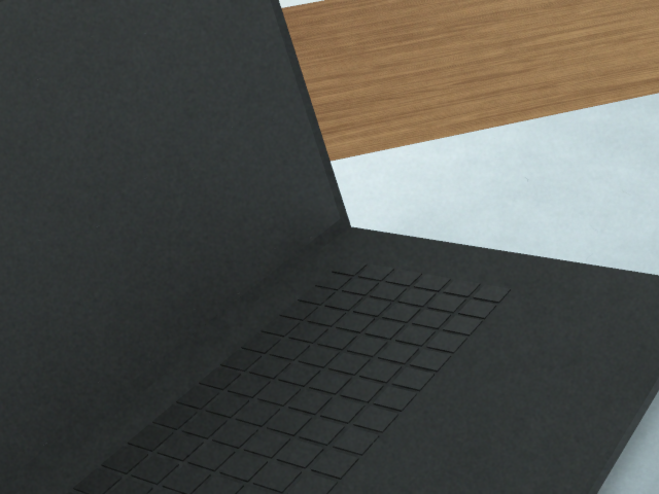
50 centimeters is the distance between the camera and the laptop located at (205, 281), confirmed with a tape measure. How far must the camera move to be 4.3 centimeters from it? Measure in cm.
45.7 centimeters
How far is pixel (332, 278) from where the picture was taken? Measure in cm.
53.8 centimeters
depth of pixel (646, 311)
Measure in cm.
47.9 centimeters
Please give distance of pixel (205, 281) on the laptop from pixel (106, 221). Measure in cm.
6.3 centimeters
